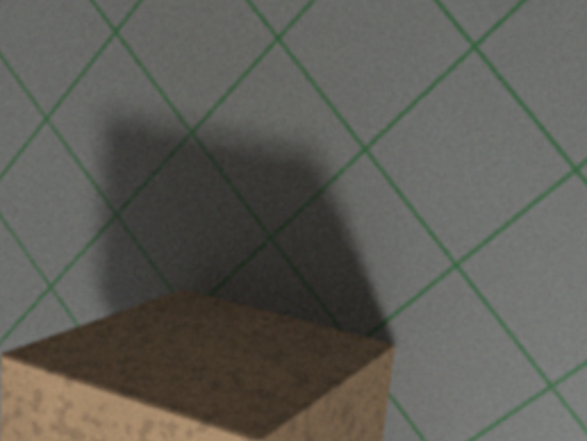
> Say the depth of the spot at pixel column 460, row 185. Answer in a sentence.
Along the camera's viewing axis, the spot at pixel column 460, row 185 is 0.273 meters out.
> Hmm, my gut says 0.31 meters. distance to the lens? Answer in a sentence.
The camera is separated from the spot at pixel column 460, row 185 by 0.273 meters.
